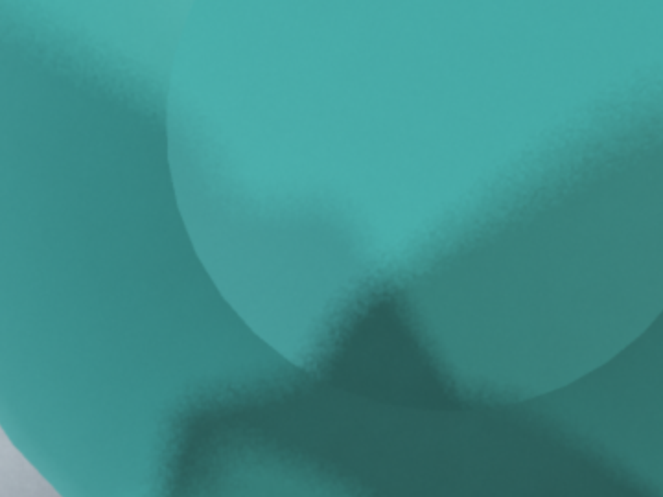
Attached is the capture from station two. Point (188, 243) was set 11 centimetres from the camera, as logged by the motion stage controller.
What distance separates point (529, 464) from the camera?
10.7 centimetres.
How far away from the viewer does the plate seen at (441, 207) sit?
10.8 centimetres.
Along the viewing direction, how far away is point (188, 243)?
Using the given value, 11 centimetres.
